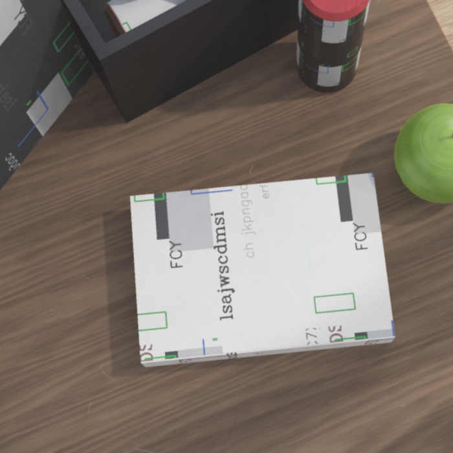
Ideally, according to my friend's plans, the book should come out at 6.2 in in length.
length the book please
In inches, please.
7.8 in
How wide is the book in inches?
5.5 in
